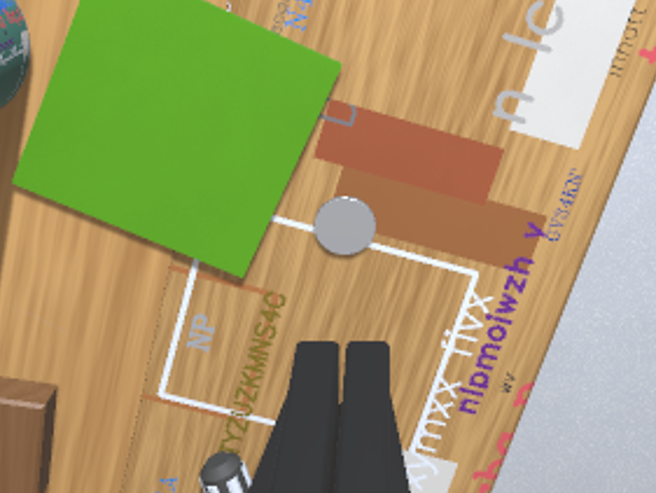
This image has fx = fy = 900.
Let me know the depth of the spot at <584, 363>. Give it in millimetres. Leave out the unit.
1123
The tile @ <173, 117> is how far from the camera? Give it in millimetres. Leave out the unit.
283
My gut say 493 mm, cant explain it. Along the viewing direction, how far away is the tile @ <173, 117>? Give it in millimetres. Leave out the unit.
283
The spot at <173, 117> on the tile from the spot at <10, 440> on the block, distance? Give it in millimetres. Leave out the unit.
124
